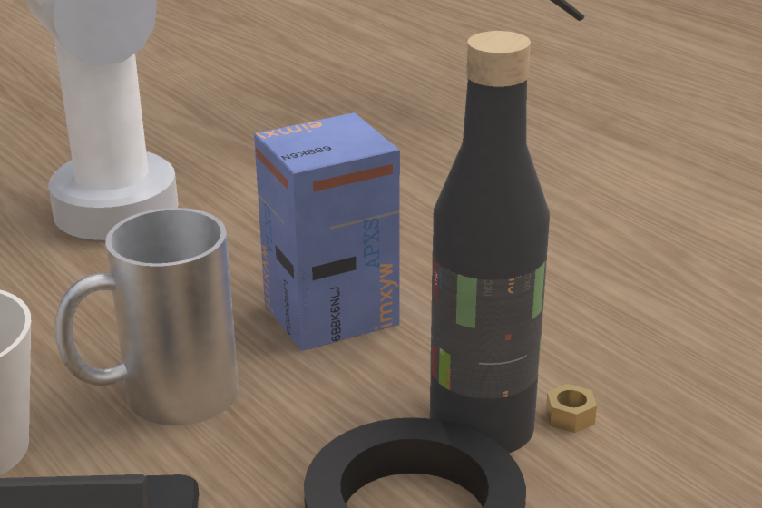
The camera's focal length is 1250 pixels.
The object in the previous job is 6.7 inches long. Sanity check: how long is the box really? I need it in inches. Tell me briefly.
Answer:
The longest visible dimension of the box is 5.5 inches.
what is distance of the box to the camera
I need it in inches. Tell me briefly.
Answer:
Seen from the camera, the box lies at a depth of 29.7 inches.
